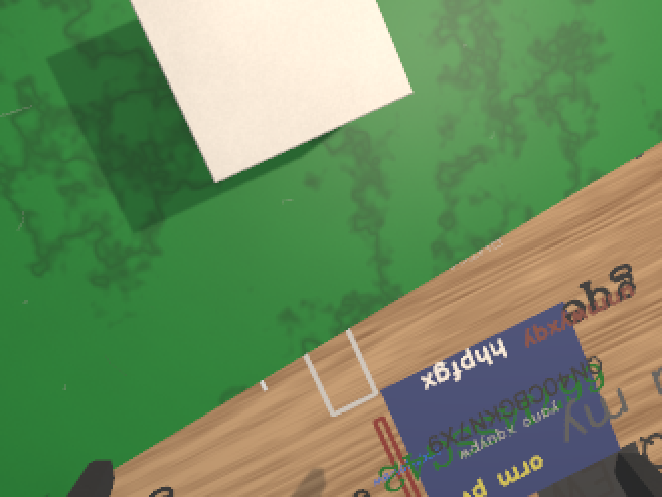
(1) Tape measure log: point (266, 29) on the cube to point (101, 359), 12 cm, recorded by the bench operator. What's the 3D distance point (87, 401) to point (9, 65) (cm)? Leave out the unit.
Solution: 10.9
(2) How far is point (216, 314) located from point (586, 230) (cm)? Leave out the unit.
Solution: 13.3
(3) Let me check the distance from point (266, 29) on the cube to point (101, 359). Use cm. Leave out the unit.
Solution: 12
